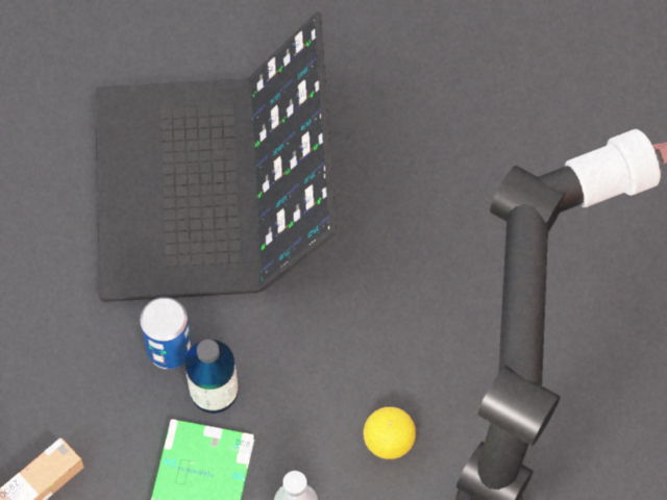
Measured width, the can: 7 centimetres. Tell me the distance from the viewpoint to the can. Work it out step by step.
True size = 7.0 cm (given)
Edge pixels: (144, 337), (189, 328)
Size in the image = sqrt((189 - 144)**2 + (337 - 328)**2) = 46 px
Focal length ~ 2140 px
Distance = focal length * true size / size in the image = 2140 * 7.0 / 46 = 325.7 cm
